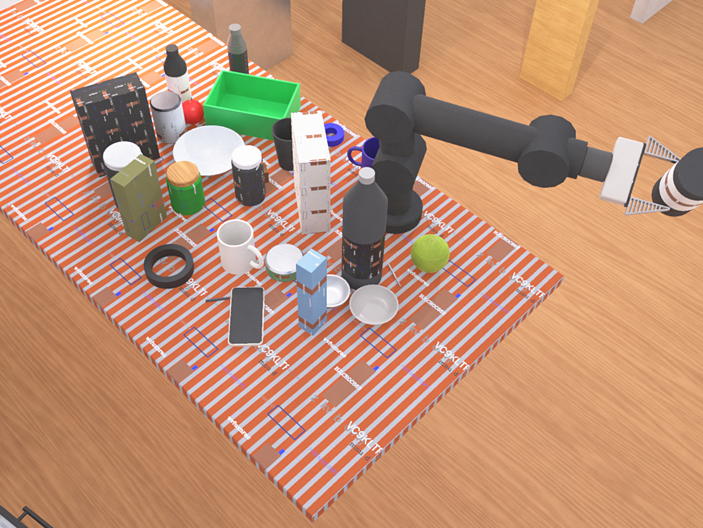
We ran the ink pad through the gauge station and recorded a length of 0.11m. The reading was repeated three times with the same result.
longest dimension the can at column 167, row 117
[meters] ~0.12m
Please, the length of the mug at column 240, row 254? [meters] ~0.12m
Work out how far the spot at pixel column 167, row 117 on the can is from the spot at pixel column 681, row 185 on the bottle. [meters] ~1.16m
